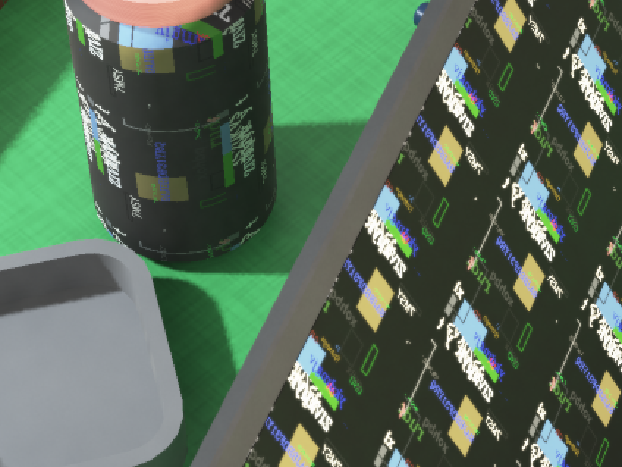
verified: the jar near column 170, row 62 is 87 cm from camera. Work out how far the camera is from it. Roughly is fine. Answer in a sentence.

The camera sees the jar near column 170, row 62 at a depth of 87 cm.

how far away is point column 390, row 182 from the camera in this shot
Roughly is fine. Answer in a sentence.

The depth of point column 390, row 182 is 74 cm.

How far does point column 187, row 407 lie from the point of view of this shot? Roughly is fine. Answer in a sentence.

Relative to the camera, point column 187, row 407 sits at a depth of 93 cm.

